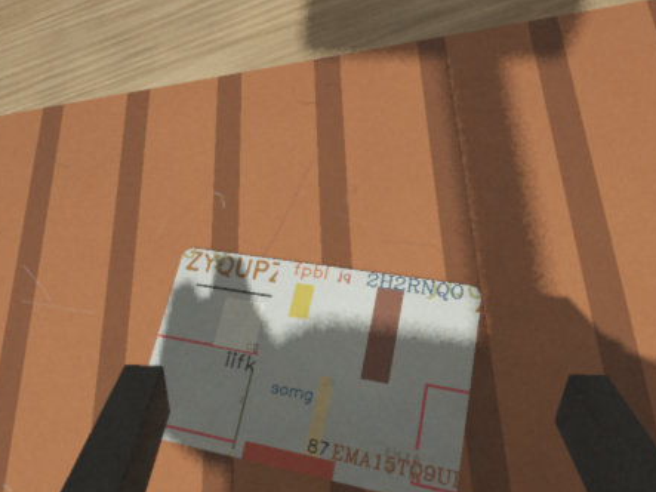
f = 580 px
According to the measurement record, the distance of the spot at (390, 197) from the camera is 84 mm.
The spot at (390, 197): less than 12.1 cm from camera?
Yes
